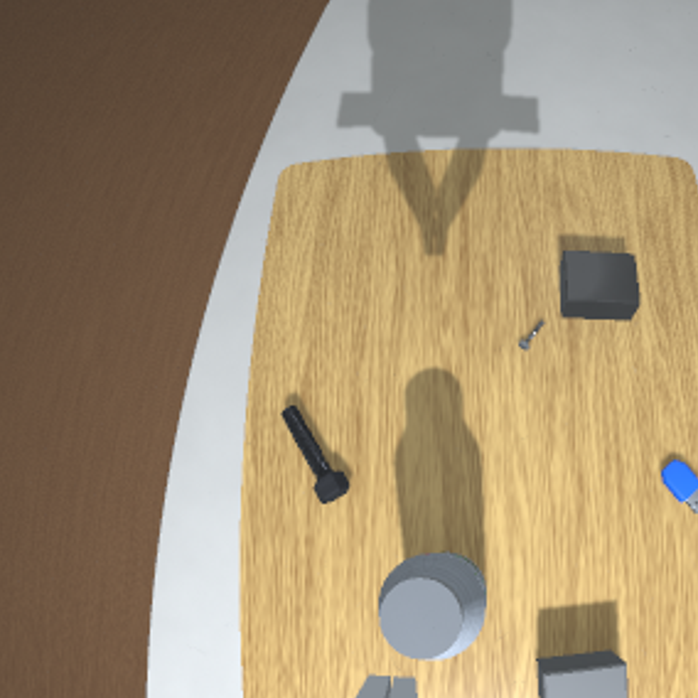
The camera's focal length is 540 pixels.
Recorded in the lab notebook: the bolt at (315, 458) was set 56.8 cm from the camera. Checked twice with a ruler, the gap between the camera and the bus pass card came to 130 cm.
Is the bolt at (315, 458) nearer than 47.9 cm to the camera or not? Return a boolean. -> False
